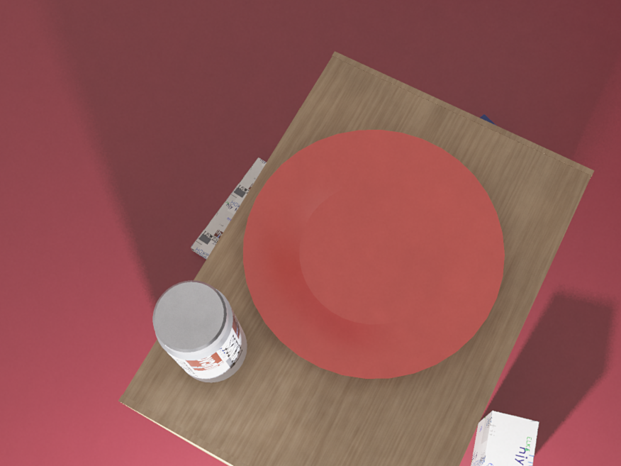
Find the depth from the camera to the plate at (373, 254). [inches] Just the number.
31.8
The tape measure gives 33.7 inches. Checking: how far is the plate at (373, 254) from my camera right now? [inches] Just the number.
33.7
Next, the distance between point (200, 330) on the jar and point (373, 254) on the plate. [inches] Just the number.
8.9
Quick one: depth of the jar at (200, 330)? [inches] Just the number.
27.2
